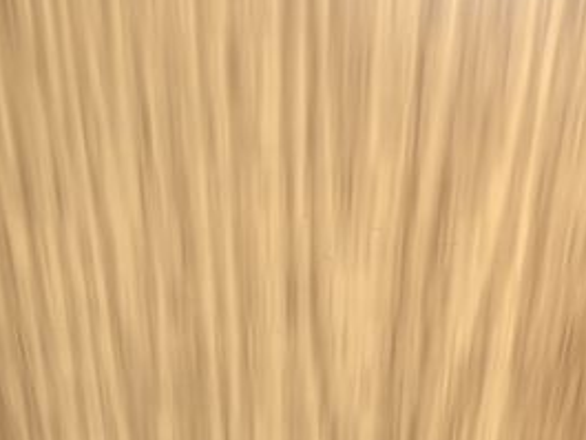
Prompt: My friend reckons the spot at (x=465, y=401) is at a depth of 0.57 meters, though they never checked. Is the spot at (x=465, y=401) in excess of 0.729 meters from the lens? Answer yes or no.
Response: no

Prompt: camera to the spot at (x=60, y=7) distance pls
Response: about 0.404 meters

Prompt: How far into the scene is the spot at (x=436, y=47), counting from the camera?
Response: about 0.414 meters

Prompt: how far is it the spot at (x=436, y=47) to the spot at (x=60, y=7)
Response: about 0.127 meters

